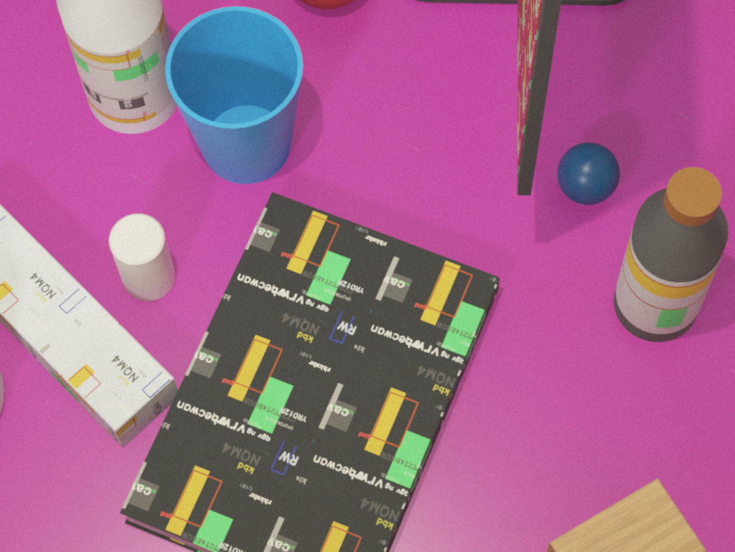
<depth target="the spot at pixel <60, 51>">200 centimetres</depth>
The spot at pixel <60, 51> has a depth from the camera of 200 centimetres.
